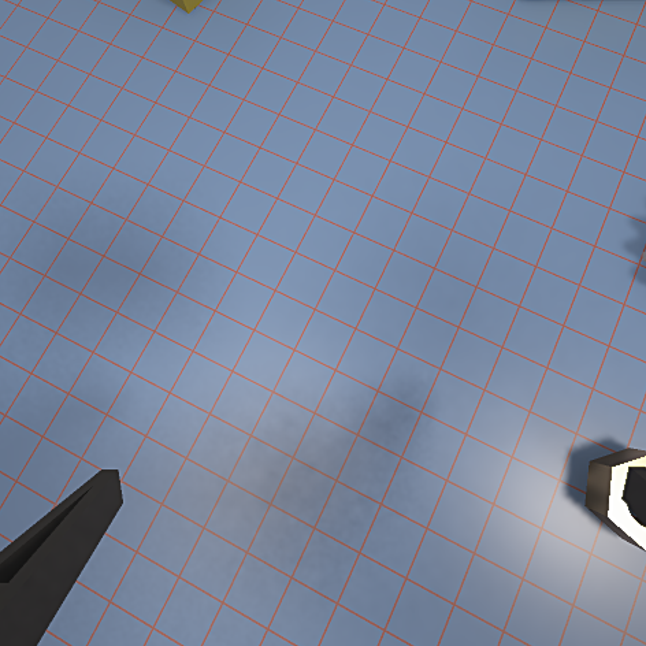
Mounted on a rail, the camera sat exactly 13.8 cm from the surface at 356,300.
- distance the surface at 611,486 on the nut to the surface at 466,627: 5.6 cm
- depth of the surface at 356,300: 13.8 cm
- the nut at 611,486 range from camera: 11.2 cm
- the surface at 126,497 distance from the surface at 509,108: 18.2 cm
